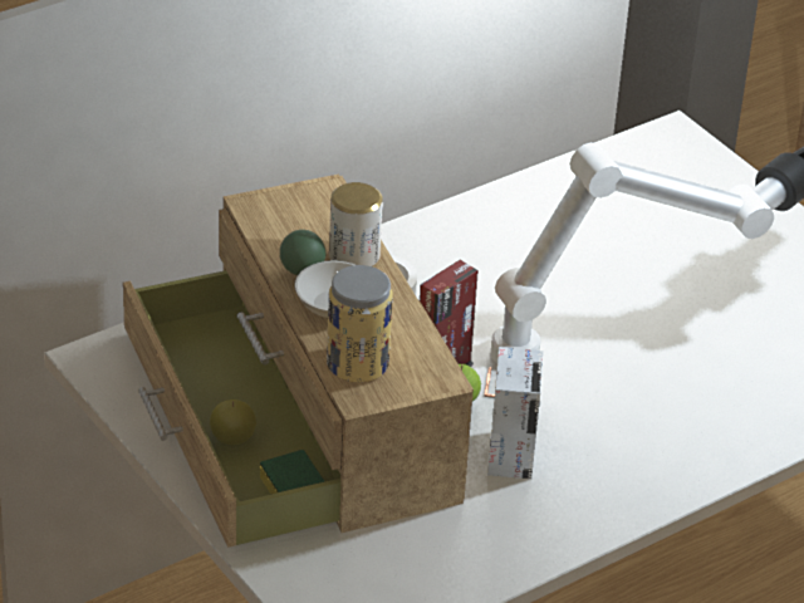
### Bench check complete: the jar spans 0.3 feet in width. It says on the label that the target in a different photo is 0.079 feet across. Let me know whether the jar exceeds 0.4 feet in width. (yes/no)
No.

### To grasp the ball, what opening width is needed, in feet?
0.2 feet.

